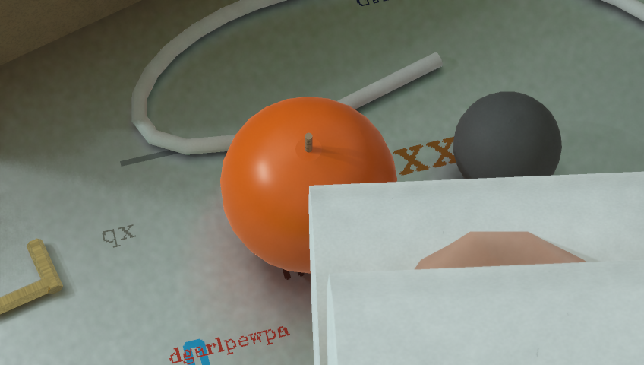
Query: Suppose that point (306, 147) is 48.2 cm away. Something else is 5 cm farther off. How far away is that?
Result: Going by the figure you gave, it's 53.2 cm.
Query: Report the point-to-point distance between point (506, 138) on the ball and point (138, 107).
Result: It comes to 11.7 cm.
